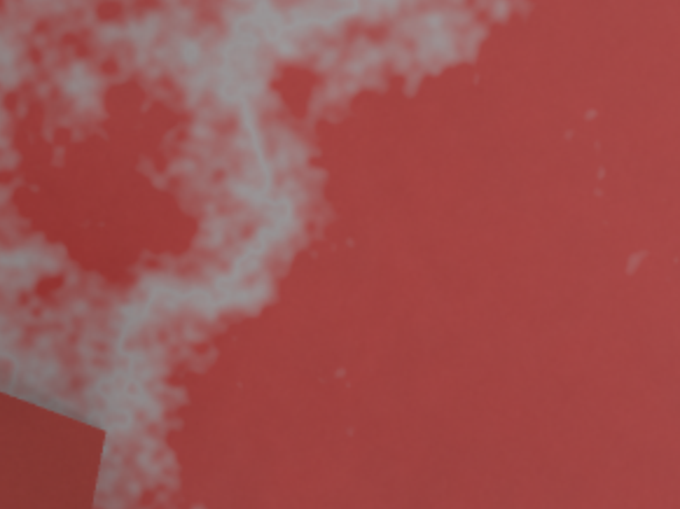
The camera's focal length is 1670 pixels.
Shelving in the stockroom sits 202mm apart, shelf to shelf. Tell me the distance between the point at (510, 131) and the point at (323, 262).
I get 27mm.

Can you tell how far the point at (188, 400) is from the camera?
Close to 207mm.

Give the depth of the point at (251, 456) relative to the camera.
It's about 210mm away.

